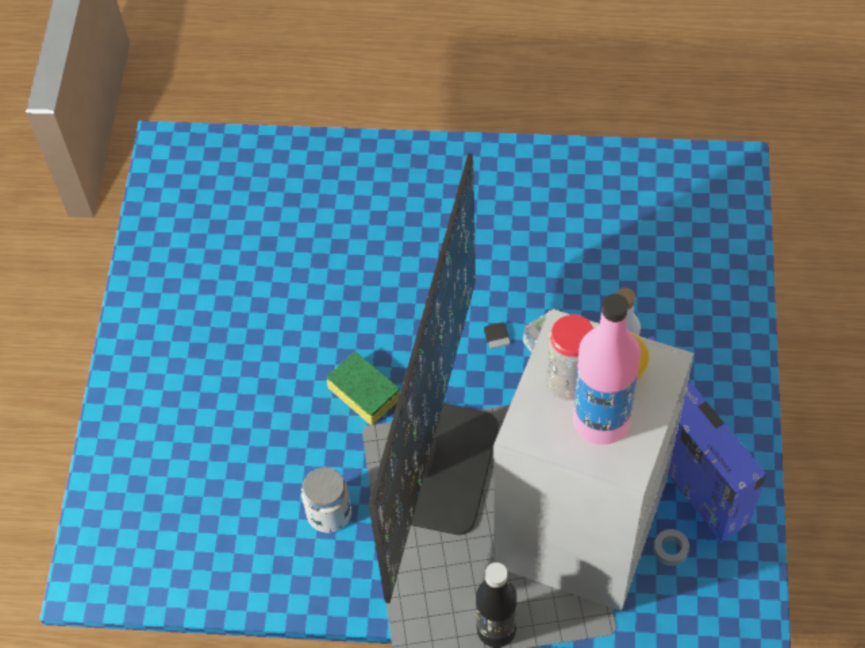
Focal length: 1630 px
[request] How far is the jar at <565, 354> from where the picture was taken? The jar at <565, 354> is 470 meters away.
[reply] I think there's been a mix-up: it looks like 2.09 meters, not 470 meters.
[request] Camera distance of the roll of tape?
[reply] 2.53 meters or so.
